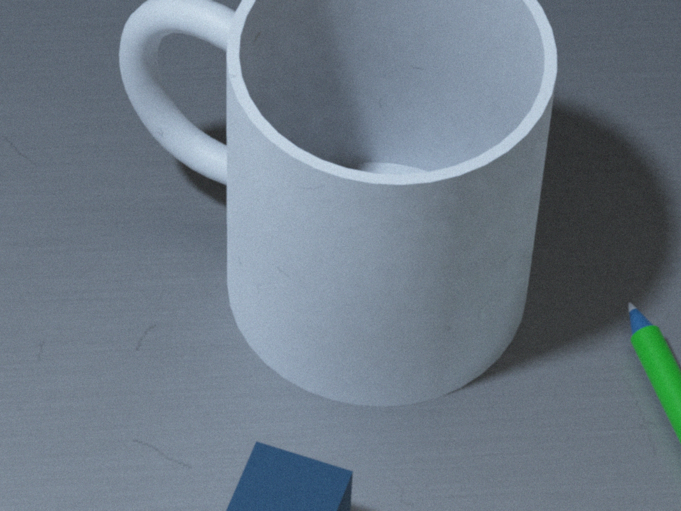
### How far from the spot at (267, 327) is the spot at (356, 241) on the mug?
5.9 centimetres

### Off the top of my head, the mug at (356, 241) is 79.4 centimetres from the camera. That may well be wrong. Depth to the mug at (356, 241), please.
72.8 centimetres

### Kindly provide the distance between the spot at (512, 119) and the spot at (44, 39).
15.2 centimetres

